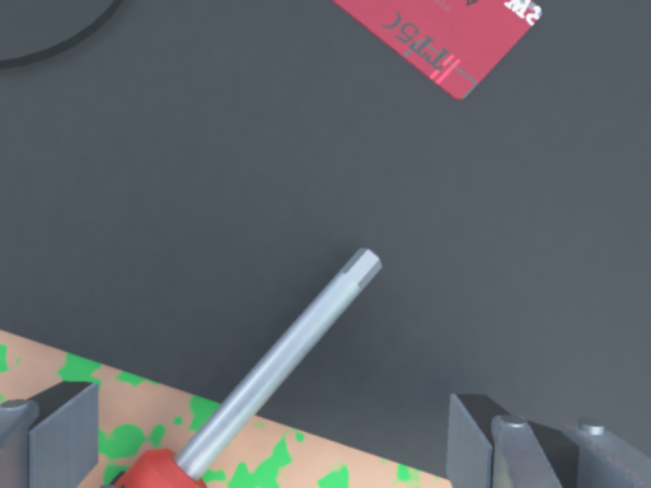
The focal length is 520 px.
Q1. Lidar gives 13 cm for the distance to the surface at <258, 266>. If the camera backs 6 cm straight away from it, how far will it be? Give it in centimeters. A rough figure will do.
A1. That comes to 19 cm.

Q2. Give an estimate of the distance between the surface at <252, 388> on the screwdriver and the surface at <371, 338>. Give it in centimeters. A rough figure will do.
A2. It comes to 3 cm.

